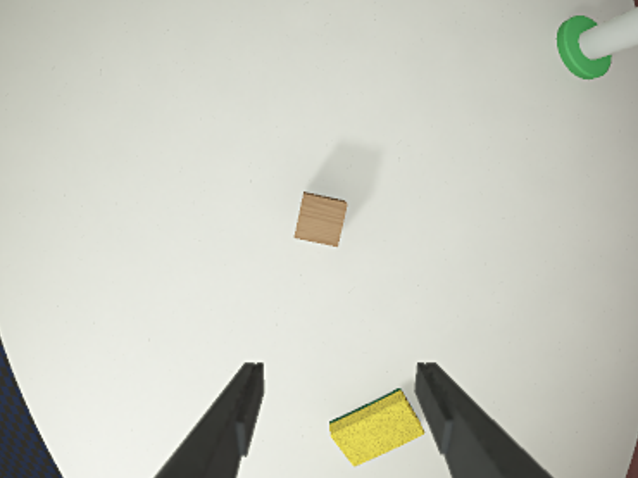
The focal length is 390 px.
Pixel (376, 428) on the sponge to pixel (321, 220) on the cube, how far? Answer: Somewhere around 276 millimetres.
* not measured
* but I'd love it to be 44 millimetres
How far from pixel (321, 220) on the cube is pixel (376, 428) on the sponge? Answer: Straight line: 276 millimetres.
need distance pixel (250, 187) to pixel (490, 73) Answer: That's roughly 319 millimetres.
